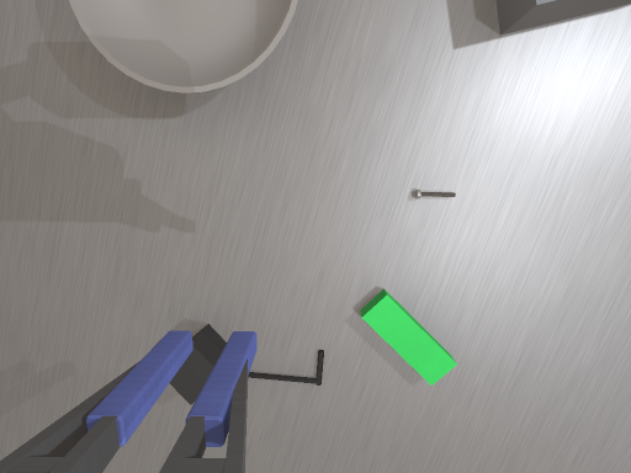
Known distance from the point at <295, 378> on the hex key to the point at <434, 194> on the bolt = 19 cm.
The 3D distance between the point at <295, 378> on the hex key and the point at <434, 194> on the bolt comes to 19 cm.
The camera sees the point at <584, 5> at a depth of 22 cm.
